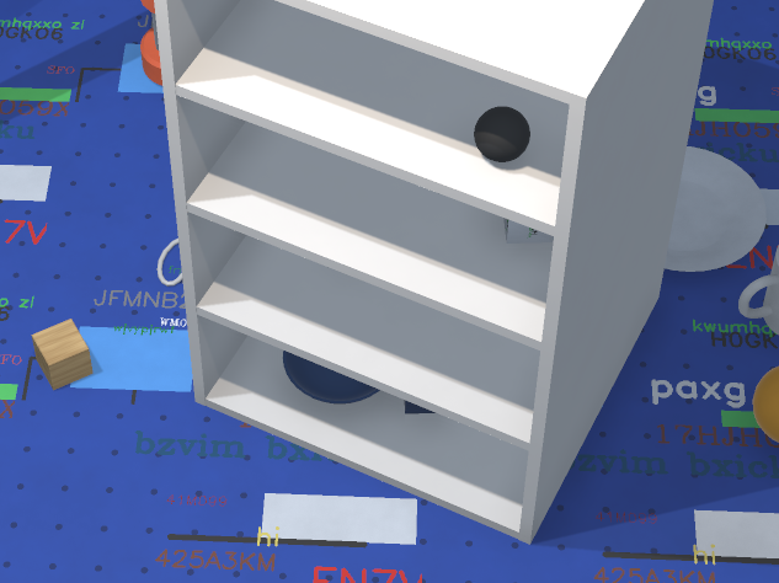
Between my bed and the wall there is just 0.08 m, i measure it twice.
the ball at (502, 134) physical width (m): 0.04
